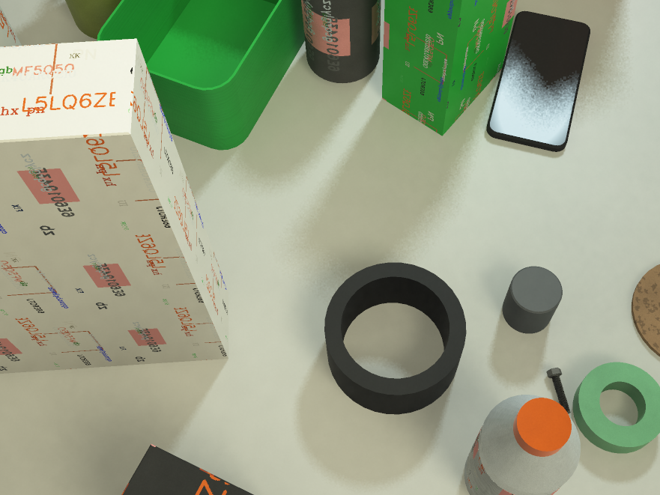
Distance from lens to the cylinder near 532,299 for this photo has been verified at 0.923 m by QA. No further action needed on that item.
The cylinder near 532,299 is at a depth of 0.923 m.
